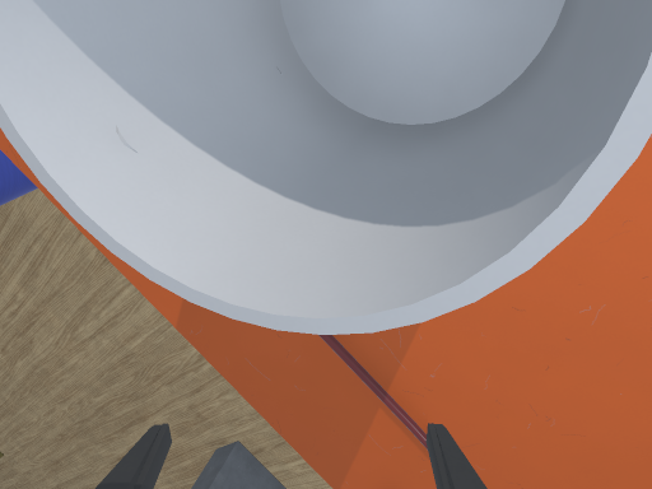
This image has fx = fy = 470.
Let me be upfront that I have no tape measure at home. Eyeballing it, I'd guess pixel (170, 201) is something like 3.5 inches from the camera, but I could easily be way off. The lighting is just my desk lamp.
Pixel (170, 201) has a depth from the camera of 3.4 inches.
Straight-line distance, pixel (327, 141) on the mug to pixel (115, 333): 64.1 inches.
